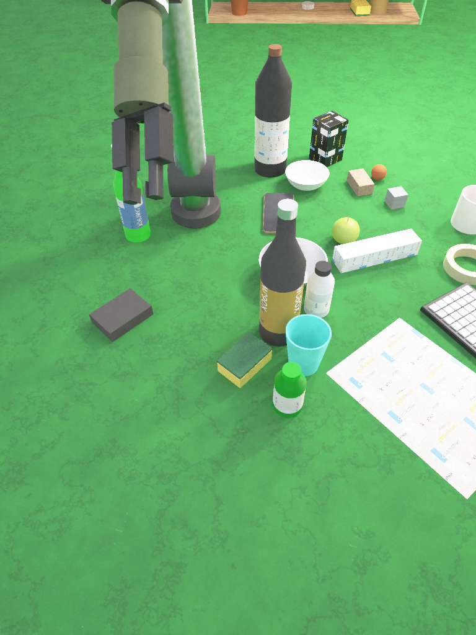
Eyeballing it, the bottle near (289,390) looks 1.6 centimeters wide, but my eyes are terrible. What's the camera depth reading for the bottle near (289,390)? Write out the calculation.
True span ≈ 4.9 cm
Edges: (274, 388), (304, 391)
Apparent span = √((304 − 274)² + (391 − 388)²) = 30 px
Focal length ≈ 480 px
Distance from the camera = focal length × true span / apparent span = 480 × 4.9 / 30 = 78.4 cm
